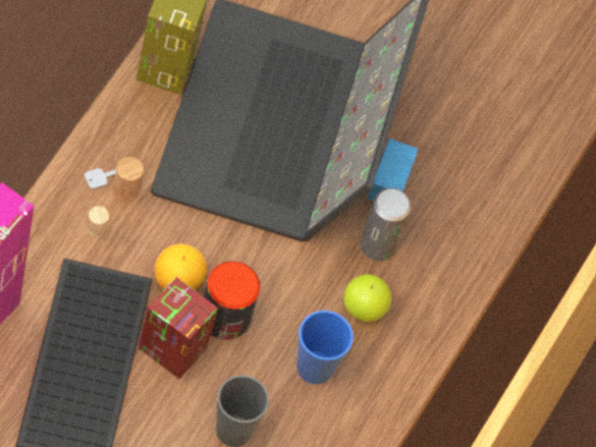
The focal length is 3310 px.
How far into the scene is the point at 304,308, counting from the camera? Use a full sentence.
The depth of the point at 304,308 is 4.74 meters.

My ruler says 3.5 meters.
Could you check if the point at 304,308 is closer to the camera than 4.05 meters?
yes

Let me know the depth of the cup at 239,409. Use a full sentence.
The cup at 239,409 sits 3.42 meters from the camera.

